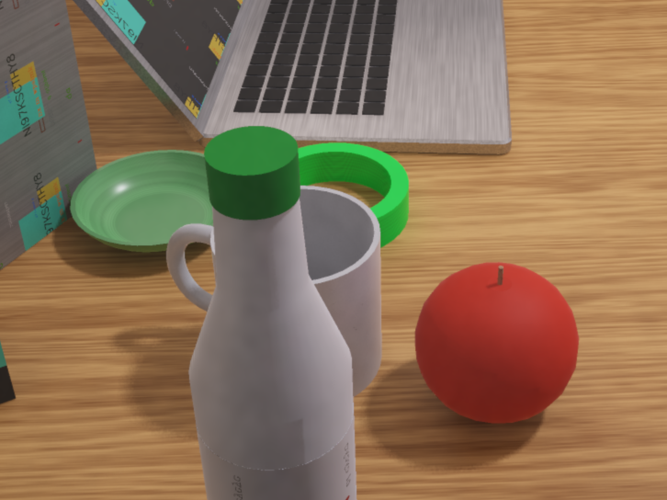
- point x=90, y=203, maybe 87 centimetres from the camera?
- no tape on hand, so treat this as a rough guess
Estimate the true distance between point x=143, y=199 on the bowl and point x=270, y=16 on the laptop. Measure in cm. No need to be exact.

Estimated: 27 centimetres.

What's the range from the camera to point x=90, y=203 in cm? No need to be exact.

The camera is 72 centimetres from point x=90, y=203.

